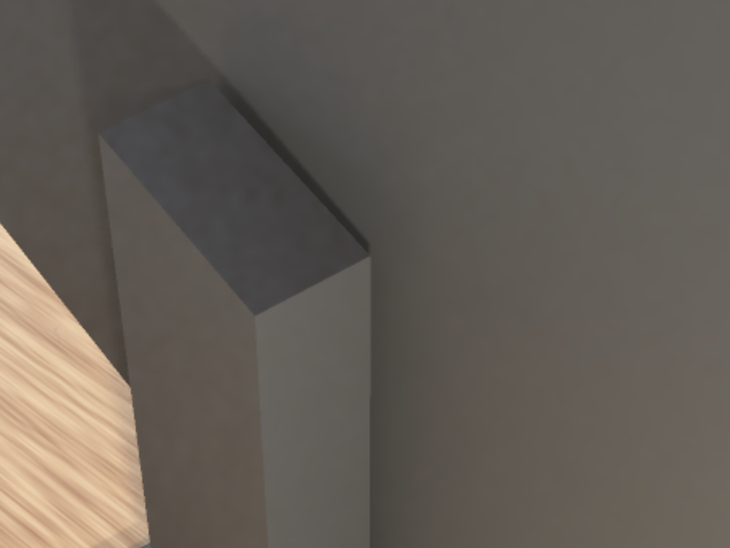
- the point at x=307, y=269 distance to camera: 423 mm.
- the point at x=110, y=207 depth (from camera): 459 mm.
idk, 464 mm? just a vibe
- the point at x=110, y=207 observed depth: 459 mm.
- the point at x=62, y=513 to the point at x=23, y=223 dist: 137 mm.
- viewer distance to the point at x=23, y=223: 622 mm.
